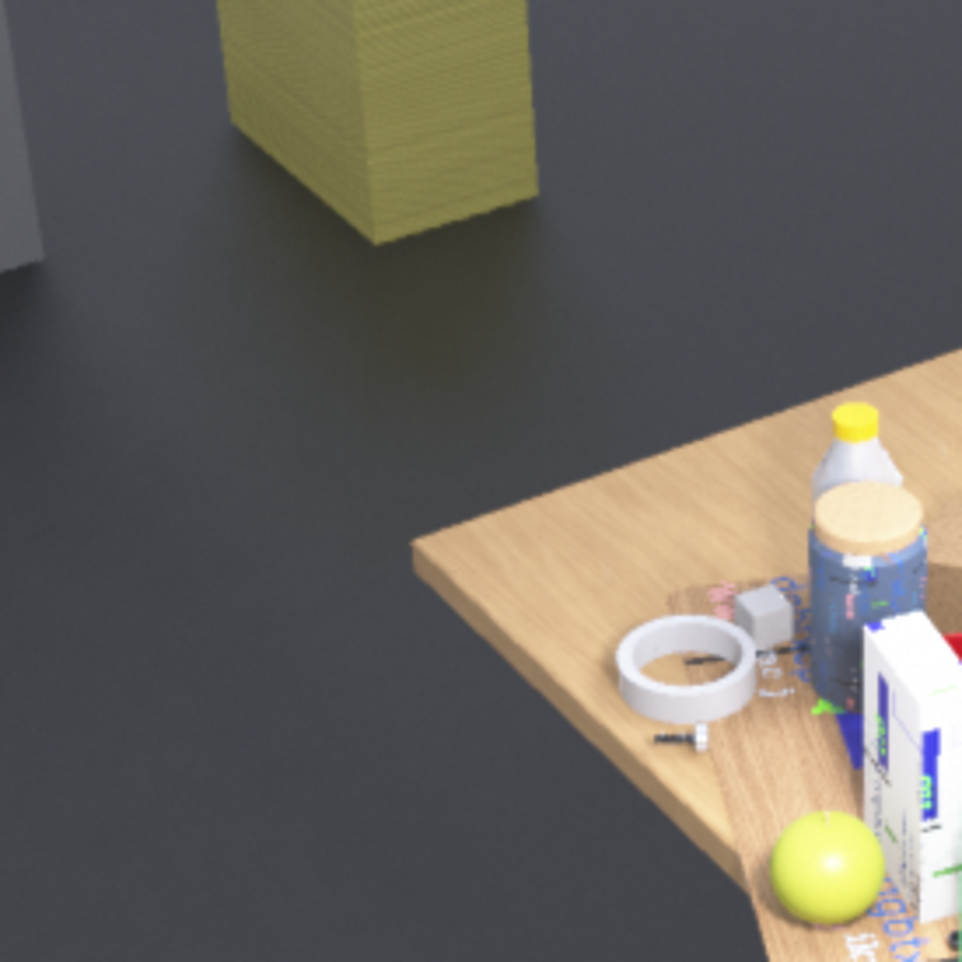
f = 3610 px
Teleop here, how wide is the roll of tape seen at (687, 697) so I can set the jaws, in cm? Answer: 9 cm
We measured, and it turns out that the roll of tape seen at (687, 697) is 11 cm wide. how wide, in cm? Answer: 11 cm
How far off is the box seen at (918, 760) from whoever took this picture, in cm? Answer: 267 cm
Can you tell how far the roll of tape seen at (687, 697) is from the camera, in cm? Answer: 296 cm
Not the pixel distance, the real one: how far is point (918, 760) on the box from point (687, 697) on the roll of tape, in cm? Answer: 34 cm
